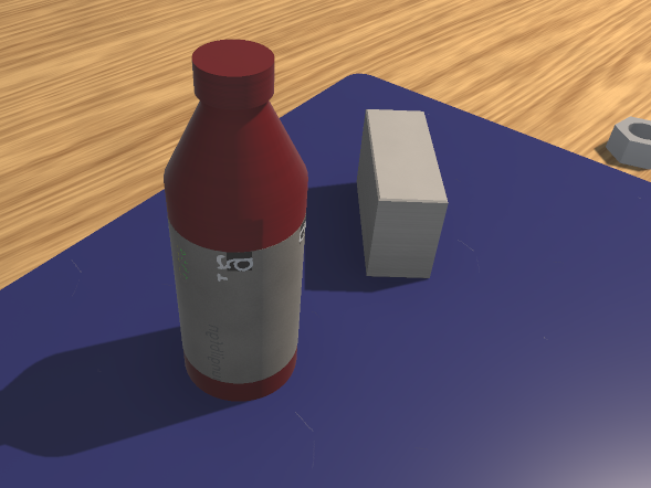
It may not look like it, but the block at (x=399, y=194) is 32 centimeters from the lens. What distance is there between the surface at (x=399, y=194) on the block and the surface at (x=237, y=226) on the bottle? 12 centimeters
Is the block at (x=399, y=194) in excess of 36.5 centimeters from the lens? No
